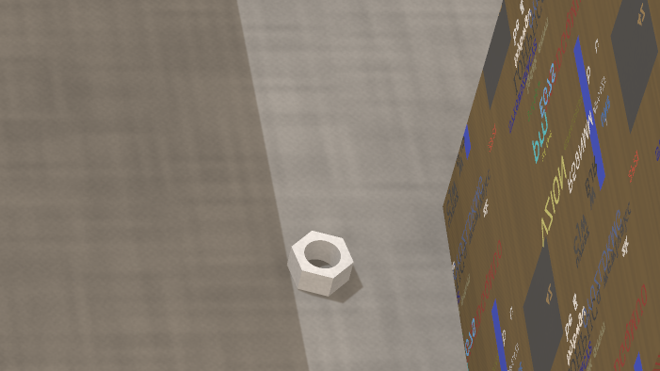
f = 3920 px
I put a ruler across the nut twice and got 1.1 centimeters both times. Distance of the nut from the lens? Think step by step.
True span = 1.1 cm (your figure)
Endpoints: (289, 255), (350, 271)
Apparent span = sqrt((350 - 289)**2 + (271 - 255)**2) = 63 px
Distance from the camera = focal length * true span / apparent span = 3920 * 1.1 / 63 = 68.4 cm
